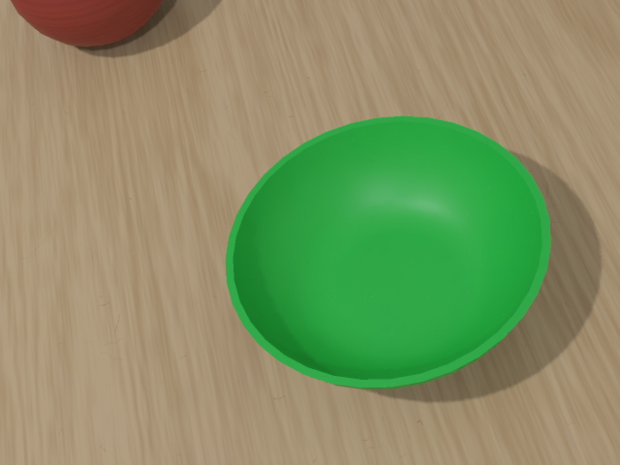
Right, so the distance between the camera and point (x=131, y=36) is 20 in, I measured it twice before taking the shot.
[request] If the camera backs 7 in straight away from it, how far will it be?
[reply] 27 in
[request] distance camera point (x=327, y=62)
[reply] 18 in
